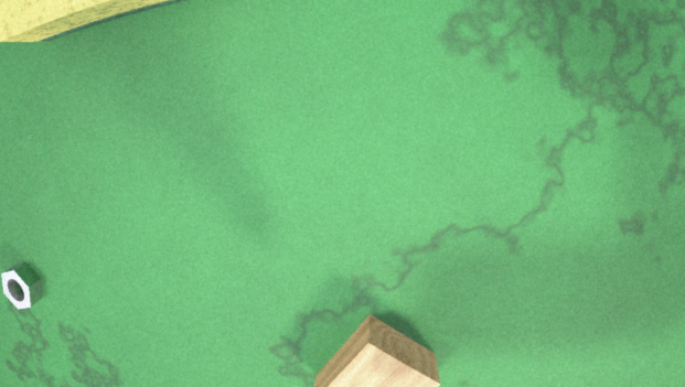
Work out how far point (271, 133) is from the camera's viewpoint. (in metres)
0.147 m
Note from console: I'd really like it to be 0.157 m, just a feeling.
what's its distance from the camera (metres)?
0.147 m
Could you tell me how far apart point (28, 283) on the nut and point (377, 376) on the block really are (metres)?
0.163 m
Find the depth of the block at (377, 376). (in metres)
0.148 m
